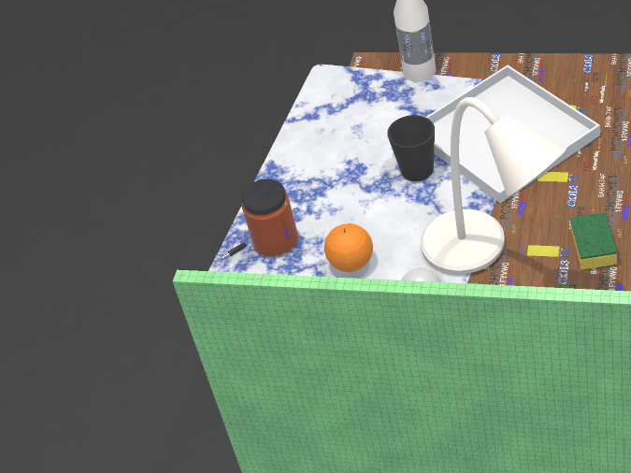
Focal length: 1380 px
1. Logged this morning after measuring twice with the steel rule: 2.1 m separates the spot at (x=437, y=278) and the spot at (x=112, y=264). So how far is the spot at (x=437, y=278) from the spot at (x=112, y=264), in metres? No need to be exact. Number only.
2.1
